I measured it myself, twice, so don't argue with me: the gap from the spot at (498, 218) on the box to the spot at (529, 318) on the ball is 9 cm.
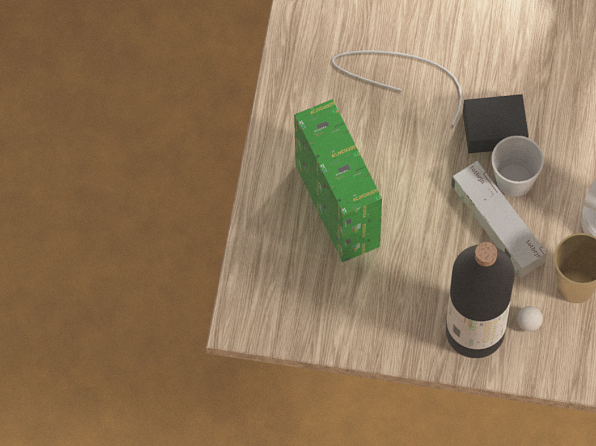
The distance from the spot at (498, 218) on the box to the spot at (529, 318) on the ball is 9 cm.
